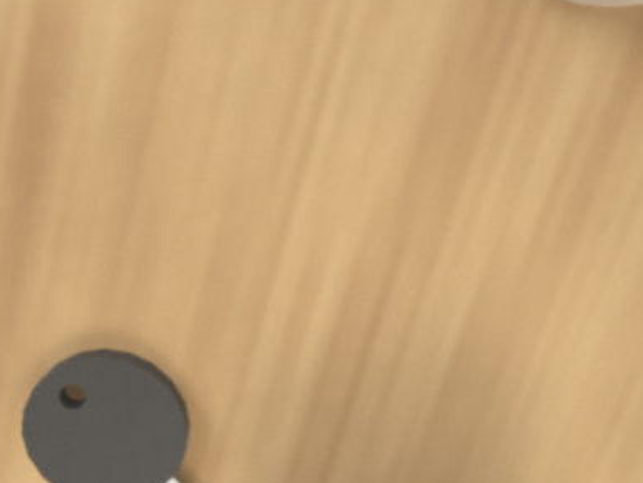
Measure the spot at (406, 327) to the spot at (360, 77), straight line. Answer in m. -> About 0.037 m
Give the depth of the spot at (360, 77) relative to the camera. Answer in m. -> About 0.113 m
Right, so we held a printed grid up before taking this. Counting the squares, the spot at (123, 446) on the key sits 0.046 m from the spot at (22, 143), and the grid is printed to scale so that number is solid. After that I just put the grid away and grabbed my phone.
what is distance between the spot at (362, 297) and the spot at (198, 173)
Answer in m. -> About 0.029 m
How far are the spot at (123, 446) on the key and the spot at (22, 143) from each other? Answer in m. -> 0.046 m
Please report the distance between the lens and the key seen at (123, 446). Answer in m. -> About 0.12 m
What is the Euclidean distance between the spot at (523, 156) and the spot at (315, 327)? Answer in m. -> About 0.038 m
